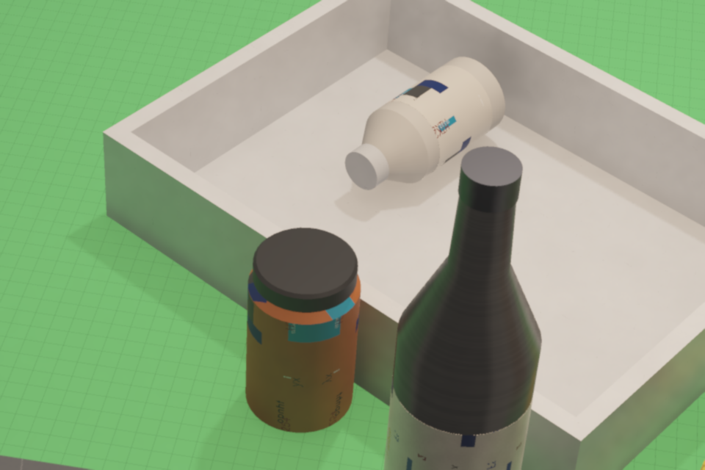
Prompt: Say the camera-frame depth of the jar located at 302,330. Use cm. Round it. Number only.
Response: 112

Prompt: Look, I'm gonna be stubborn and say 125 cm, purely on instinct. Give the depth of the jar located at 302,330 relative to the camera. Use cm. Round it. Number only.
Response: 112

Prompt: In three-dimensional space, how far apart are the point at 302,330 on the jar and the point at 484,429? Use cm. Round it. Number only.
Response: 17

